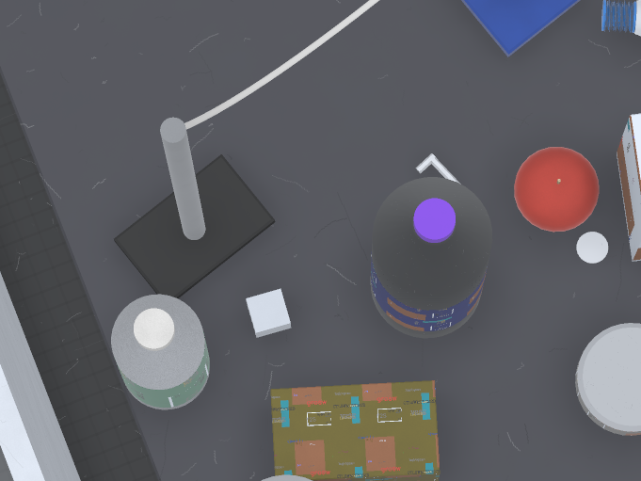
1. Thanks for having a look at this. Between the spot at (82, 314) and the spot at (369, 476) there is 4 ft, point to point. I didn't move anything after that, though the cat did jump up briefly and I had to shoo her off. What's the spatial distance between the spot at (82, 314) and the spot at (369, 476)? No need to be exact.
4 ft
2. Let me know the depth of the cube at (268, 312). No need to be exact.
about 14 ft
